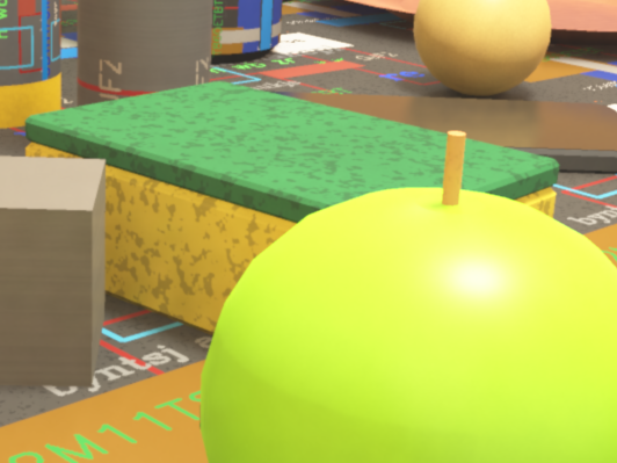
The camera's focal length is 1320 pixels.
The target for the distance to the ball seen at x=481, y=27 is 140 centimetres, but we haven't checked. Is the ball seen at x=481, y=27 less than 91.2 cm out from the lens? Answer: yes
